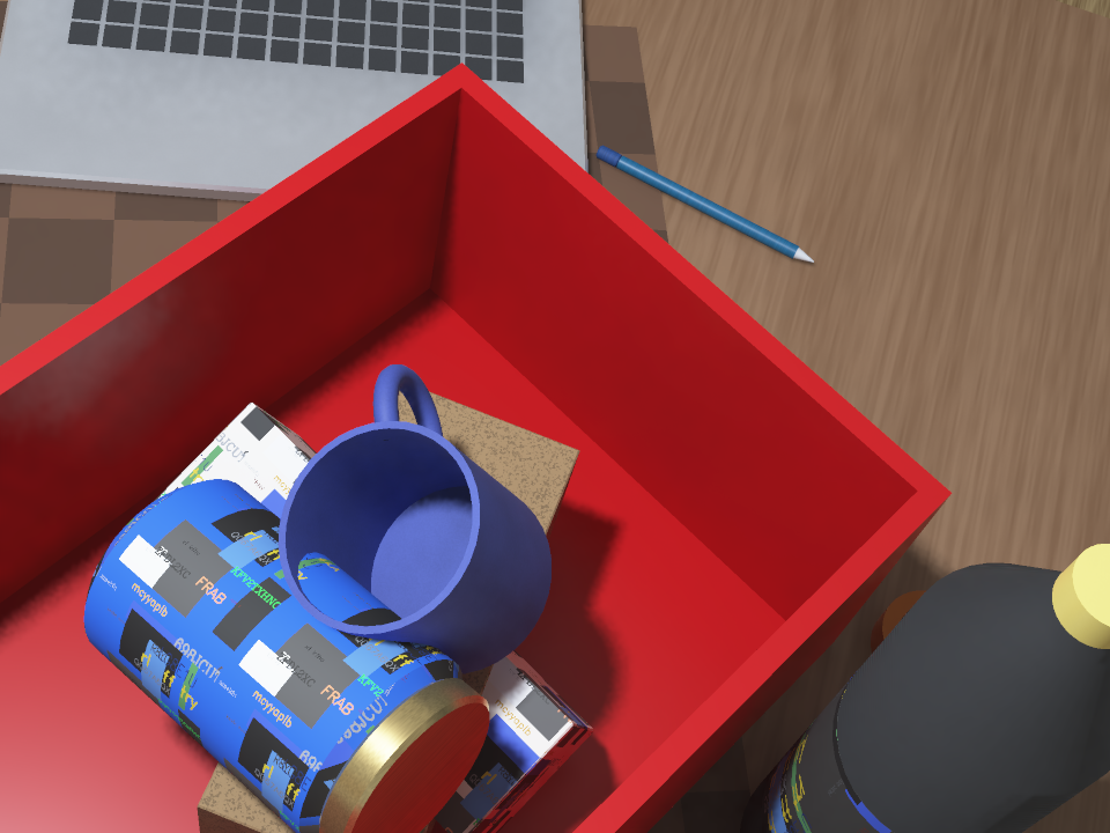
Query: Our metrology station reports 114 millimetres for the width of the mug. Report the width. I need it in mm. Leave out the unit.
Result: 114
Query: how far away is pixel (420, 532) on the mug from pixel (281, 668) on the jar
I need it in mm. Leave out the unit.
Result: 115
